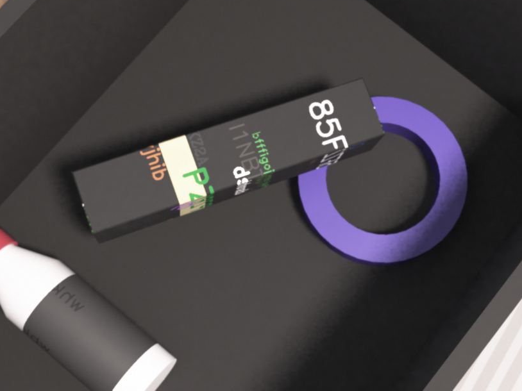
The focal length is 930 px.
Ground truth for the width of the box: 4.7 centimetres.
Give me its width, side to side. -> 4.7 centimetres
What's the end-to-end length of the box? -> About 18.3 centimetres
